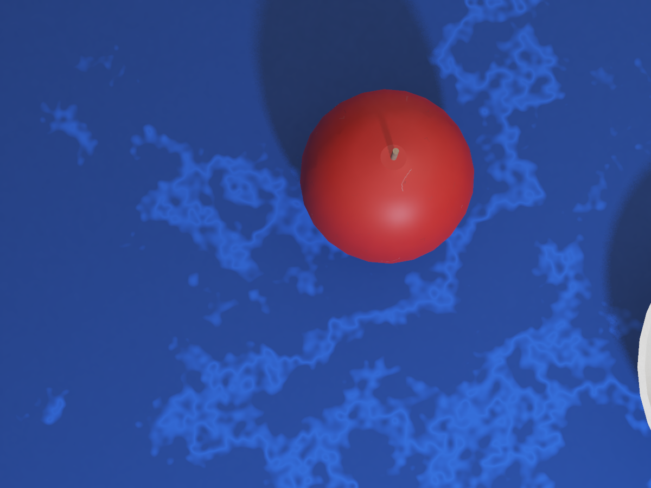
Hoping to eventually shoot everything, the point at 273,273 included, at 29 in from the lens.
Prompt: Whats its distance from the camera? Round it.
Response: The z-distance from the camera to the point at 273,273 is 25 in.

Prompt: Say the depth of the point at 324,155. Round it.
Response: The camera is separated from the point at 324,155 by 23 in.

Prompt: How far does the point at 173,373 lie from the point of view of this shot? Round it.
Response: The camera is separated from the point at 173,373 by 25 in.

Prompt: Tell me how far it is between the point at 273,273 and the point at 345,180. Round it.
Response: In the real scene, the point at 273,273 and the point at 345,180 are separated by 3 in, point to point.

